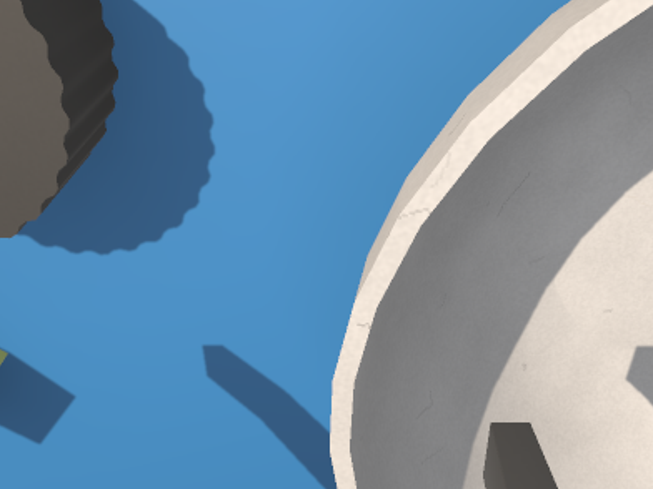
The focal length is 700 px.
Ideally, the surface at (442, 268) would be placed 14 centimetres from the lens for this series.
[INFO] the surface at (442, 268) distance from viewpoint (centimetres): 13.6
